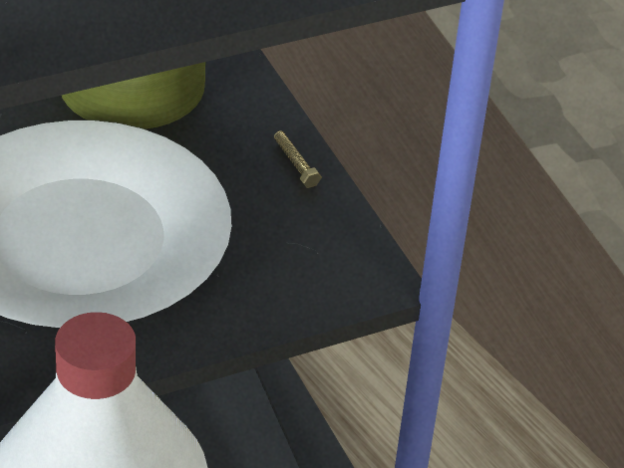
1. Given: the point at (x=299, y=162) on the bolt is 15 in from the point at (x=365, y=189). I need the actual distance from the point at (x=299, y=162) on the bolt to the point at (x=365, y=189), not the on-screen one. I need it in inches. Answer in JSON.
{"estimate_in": 15}
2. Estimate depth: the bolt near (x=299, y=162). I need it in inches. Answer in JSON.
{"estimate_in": 46.7}
